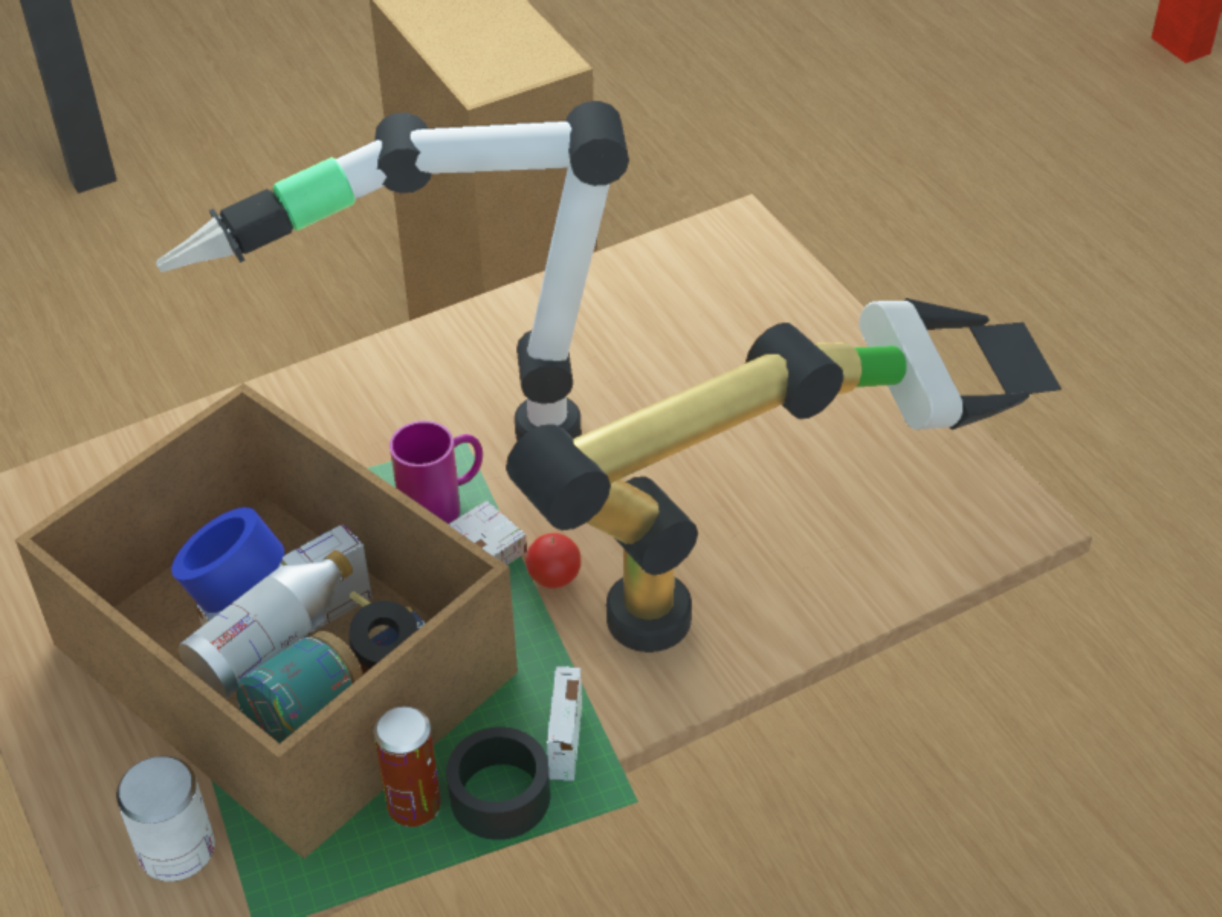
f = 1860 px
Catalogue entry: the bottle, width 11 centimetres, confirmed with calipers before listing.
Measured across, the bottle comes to 11 centimetres.
